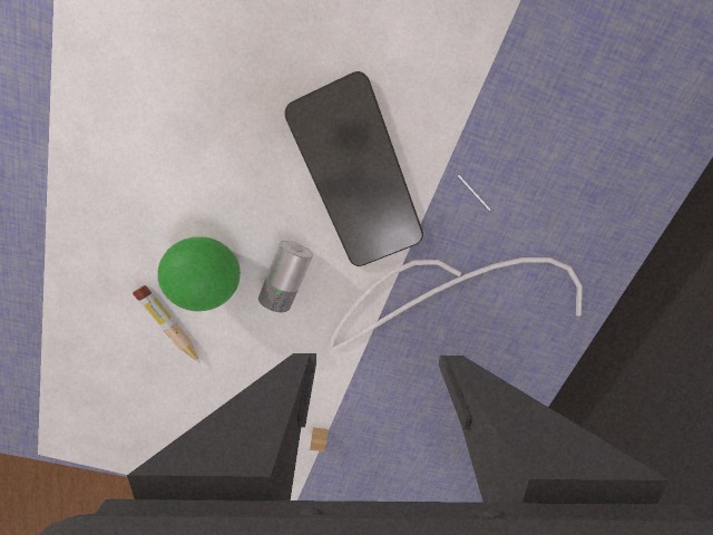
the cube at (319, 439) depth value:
39 cm
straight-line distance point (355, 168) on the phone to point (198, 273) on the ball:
16 cm
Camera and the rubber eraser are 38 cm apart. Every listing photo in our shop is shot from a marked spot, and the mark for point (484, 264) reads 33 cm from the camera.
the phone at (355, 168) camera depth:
29 cm
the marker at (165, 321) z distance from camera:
33 cm
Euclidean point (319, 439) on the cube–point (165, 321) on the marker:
22 cm
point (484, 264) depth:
33 cm
